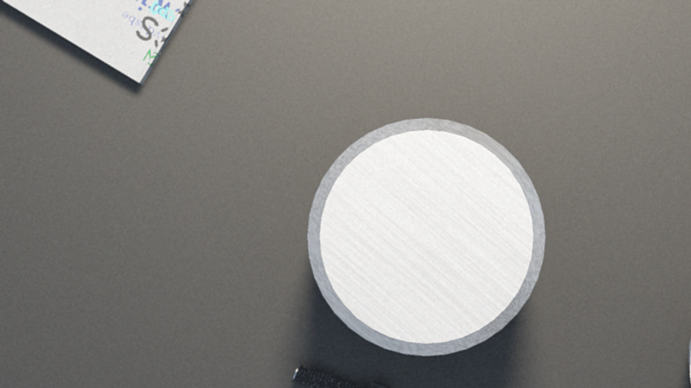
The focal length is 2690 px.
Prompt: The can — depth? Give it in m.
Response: Maybe 0.832 m.

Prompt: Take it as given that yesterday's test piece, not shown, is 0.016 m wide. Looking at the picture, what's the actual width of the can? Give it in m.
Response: About 0.073 m across.

